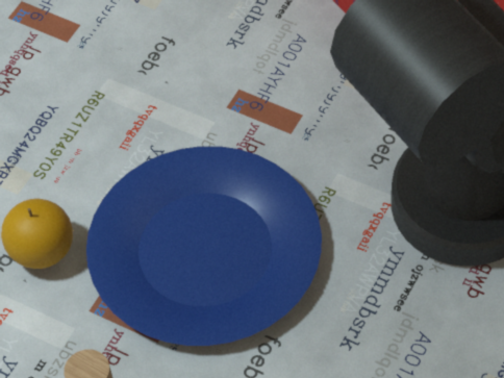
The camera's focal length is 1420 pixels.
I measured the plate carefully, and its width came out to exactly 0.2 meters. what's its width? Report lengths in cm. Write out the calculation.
True size = 20.0 cm (your figure)
There's nothing to calculate: the width is 20.0 cm.
